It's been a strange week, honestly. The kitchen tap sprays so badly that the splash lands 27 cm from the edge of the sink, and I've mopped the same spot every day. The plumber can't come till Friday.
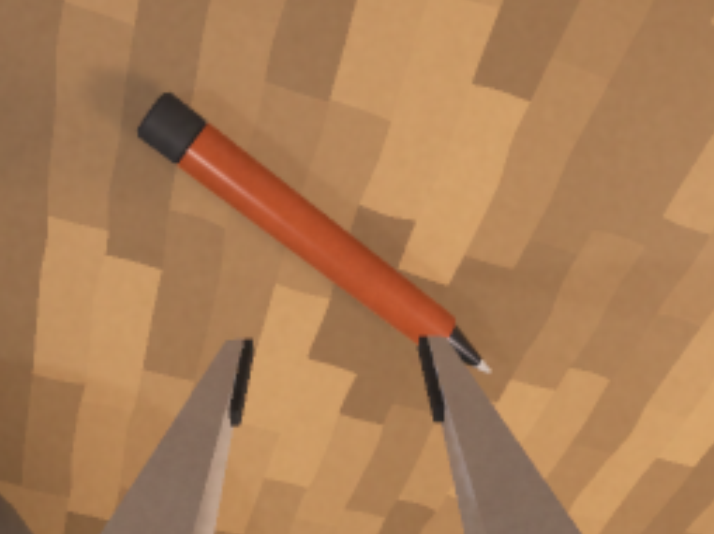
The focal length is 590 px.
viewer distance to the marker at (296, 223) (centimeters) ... 17
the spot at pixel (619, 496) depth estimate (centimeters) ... 24
